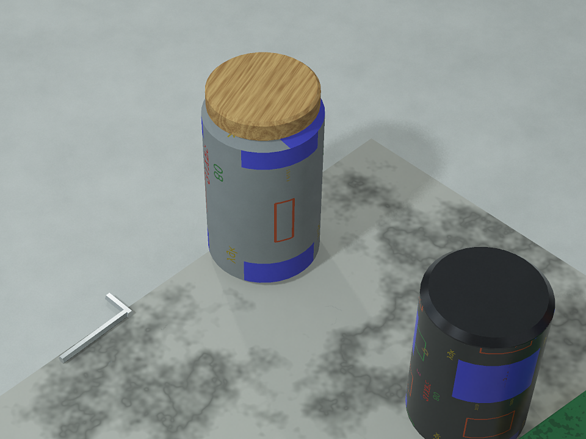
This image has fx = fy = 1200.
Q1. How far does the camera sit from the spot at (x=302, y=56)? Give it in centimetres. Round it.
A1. 98

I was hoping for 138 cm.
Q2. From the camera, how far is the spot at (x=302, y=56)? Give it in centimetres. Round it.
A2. 98

